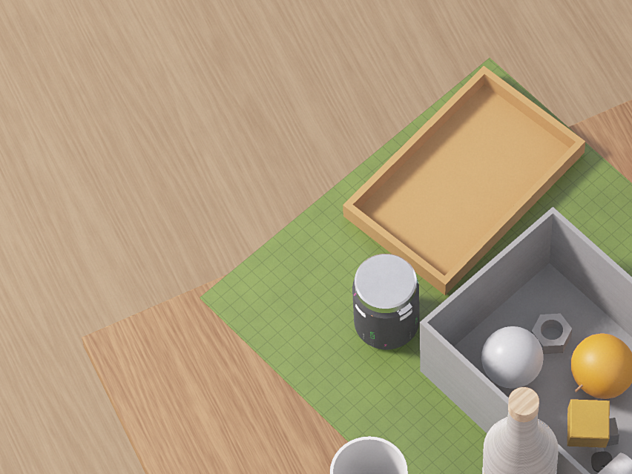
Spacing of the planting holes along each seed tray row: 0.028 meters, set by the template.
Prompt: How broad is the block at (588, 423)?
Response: The width across the block at (588, 423) works out to 0.04 meters.

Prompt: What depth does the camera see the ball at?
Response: Measured from the camera, the ball is 3.25 meters away.

